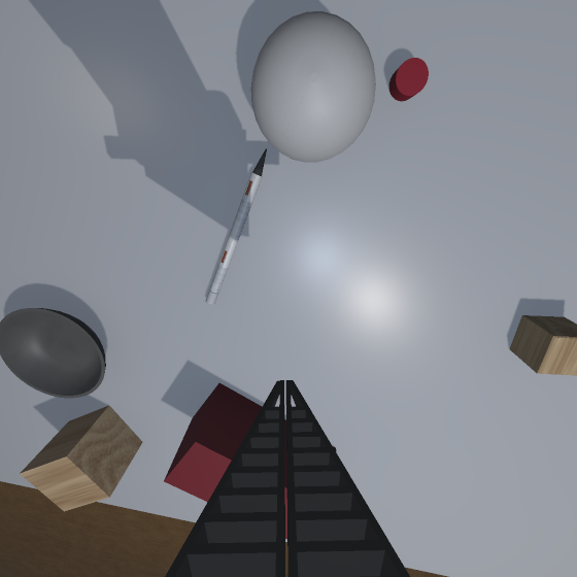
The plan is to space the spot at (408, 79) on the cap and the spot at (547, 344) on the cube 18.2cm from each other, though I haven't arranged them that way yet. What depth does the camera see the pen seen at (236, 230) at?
Approximately 21.2cm.
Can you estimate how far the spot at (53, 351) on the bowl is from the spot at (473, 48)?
Somewhere around 40.4cm.
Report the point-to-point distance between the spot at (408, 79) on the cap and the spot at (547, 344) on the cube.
20.7cm
